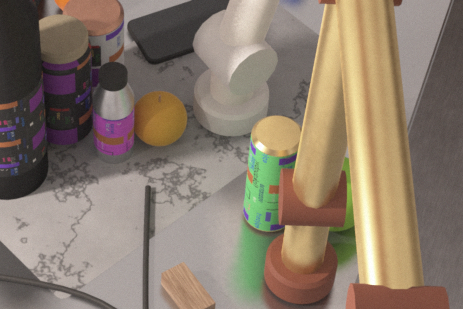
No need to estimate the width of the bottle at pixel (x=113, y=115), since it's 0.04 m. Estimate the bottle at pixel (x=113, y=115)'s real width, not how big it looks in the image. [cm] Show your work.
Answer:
Real span ≈ 4.0 cm (given)
There's nothing to calculate: the width is 4.0 cm.
